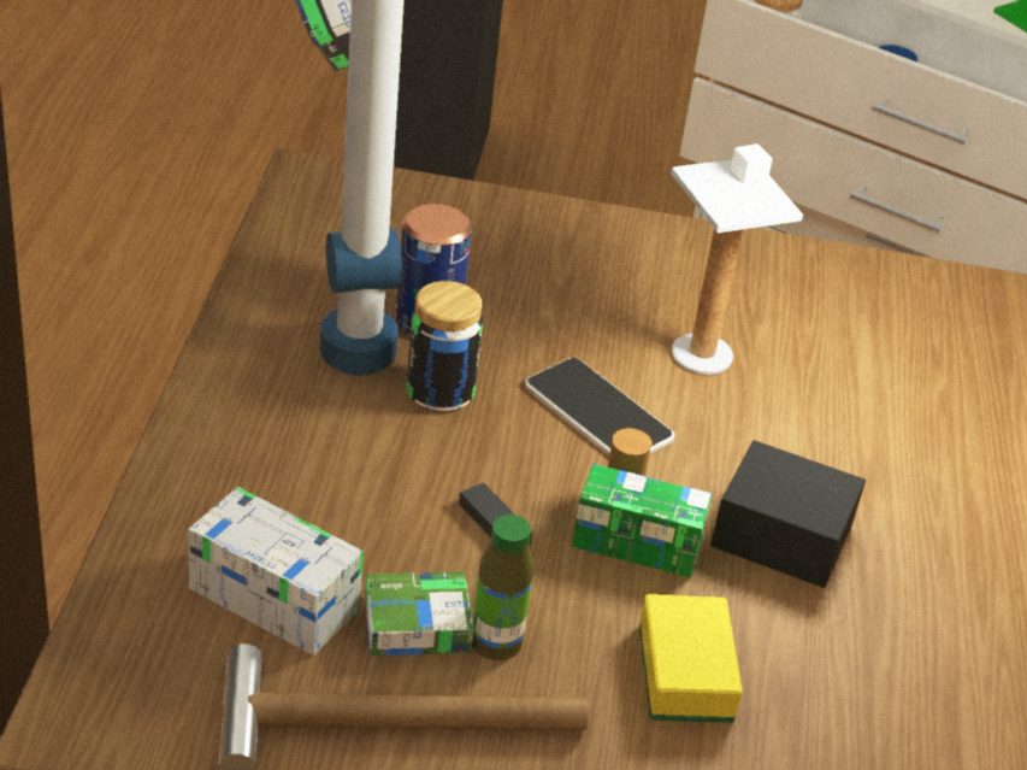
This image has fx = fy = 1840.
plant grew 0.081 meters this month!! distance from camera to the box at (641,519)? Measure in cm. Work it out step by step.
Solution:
Actual size ≈ 10.8 cm
Edge pixels: (579, 504), (702, 536)
Apparent size = √((702 - 579)² + (536 - 504)²) = 127 px
Distance from the camera = focal length × actual size / apparent size = 1840 × 10.8 / 127 = 156.5 cm
